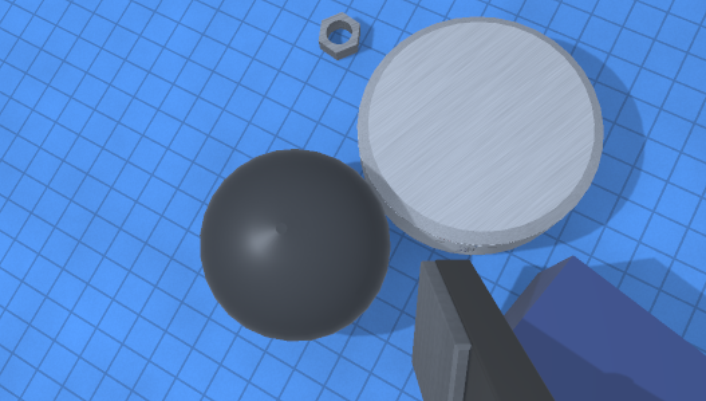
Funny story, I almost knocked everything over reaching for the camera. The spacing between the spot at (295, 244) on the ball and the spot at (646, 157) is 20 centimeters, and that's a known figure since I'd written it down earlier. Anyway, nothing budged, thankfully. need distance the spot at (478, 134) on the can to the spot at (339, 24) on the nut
Straight line: 11.2 centimeters.
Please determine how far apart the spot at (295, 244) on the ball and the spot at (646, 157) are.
The stated value is 20 centimeters.
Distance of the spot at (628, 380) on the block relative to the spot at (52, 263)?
Straight line: 29.1 centimeters.
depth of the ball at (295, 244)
29.9 centimeters.
